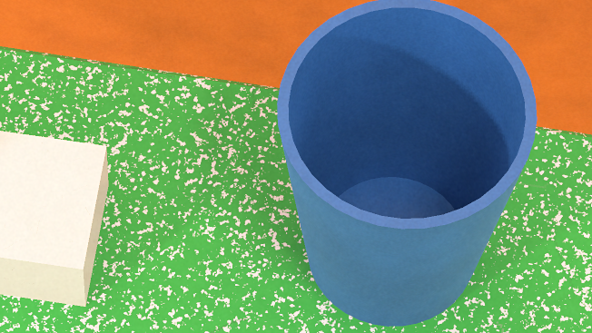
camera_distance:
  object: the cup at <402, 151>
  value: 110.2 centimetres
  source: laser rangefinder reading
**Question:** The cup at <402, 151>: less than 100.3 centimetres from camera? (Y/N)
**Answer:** N

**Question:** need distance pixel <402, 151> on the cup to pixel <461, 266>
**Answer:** 5.4 centimetres

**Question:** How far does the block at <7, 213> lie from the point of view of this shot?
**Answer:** 108.1 centimetres

